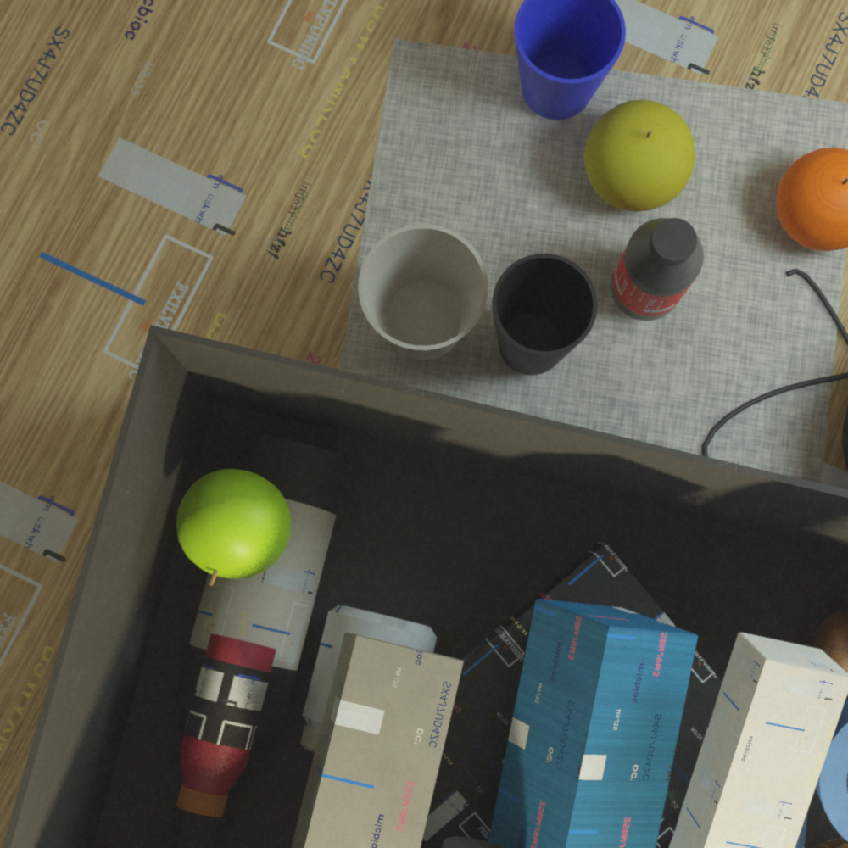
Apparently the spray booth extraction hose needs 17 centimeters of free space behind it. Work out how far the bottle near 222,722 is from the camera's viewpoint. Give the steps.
Real size ≈ 4.2 cm
Edge pixels: (188, 718), (253, 735)
Size in pixels = √((253 − 188)² + (735 − 718)²) = 67 px
Focal length ≈ 1330 px
Depth = focal length × real size / size in pixels = 1330 × 4.2 / 67 = 83.4 cm
